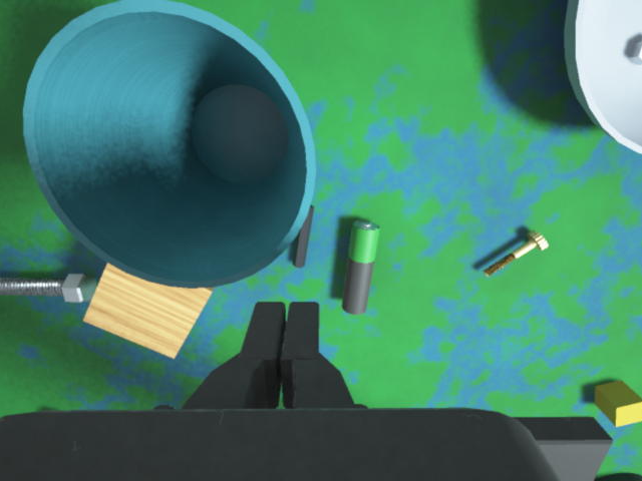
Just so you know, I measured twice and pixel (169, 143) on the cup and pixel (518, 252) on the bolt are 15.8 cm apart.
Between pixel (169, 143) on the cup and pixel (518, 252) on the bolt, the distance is 15.8 cm.
